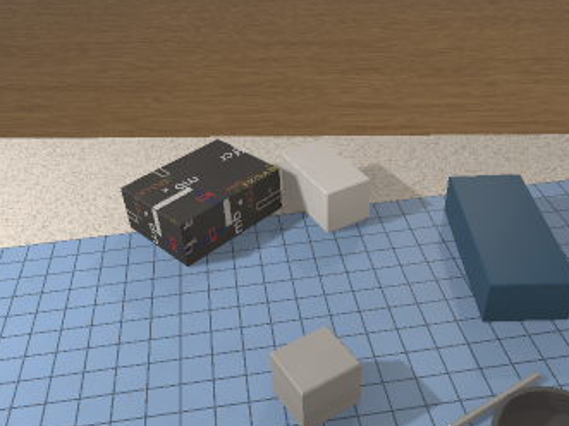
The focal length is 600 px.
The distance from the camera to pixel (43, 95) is 217.7 centimeters.
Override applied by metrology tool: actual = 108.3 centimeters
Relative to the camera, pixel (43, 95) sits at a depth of 108.3 centimeters.
